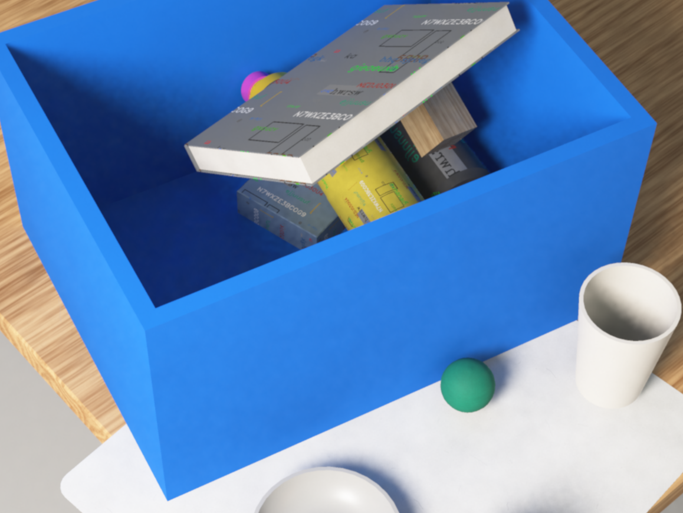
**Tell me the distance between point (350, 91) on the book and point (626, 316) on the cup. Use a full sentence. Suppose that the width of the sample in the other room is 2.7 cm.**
Taking depth into account, point (350, 91) on the book and point (626, 316) on the cup are 28.9 cm apart.

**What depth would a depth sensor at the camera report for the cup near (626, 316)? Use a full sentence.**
The distance from the camera to the cup near (626, 316) is 124.1 cm.

